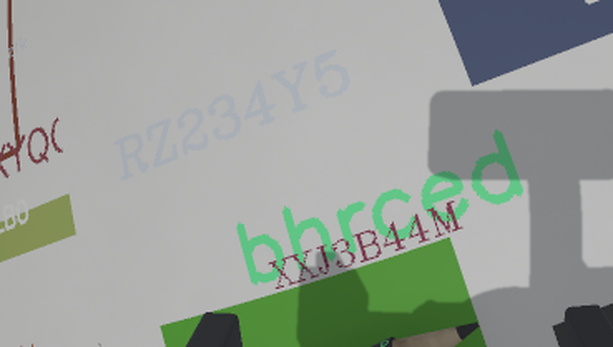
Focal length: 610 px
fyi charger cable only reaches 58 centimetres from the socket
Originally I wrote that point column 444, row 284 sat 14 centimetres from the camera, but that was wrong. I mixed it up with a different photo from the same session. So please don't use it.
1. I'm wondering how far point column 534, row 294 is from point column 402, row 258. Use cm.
4.4 cm
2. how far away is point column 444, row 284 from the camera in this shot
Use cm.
19 cm
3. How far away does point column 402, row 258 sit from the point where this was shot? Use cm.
19.5 cm
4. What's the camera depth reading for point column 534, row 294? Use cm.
17.9 cm
